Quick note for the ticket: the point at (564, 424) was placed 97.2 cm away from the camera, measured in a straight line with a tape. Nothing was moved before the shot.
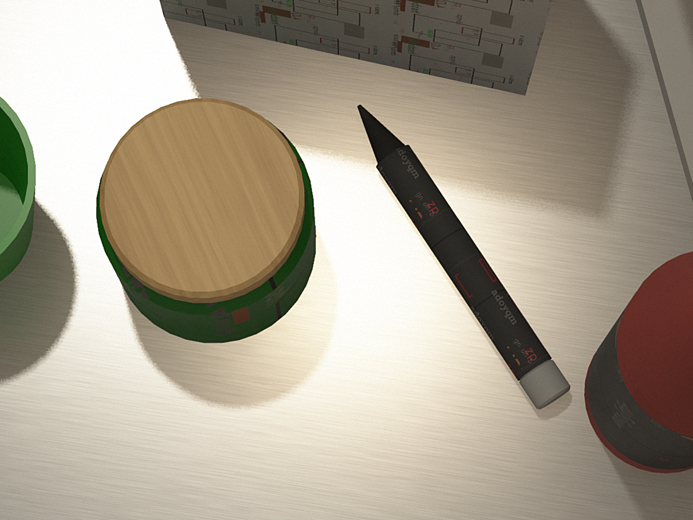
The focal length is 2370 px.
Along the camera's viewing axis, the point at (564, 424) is 97.2 cm out.
